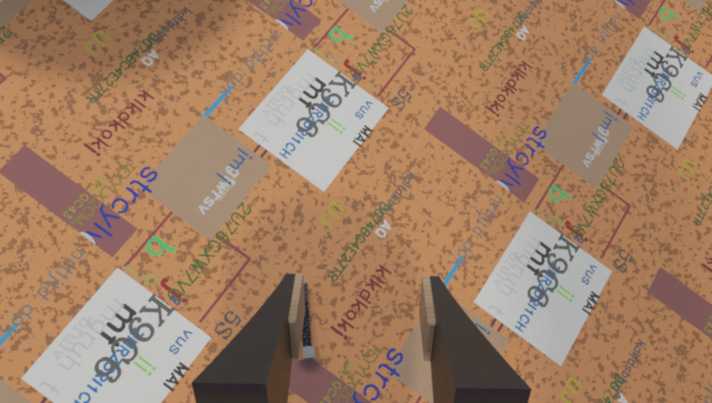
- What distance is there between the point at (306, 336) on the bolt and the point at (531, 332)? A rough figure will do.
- 12 centimeters
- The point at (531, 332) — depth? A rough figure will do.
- 30 centimeters
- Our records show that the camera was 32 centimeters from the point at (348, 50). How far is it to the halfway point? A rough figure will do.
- 16 centimeters
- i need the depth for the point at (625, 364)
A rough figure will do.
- 30 centimeters
